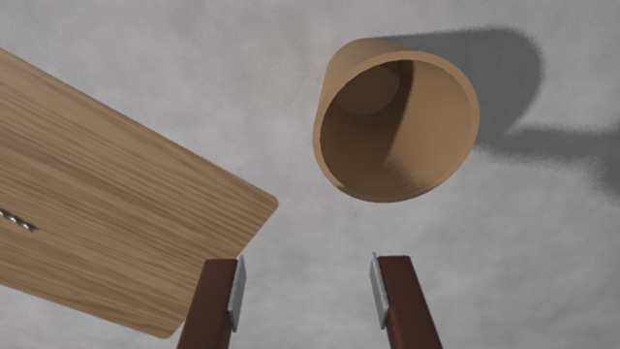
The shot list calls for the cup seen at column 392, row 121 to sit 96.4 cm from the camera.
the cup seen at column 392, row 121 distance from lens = 19.3 cm.
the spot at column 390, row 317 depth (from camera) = 8.9 cm.
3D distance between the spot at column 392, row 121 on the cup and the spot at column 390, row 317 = 12.6 cm.
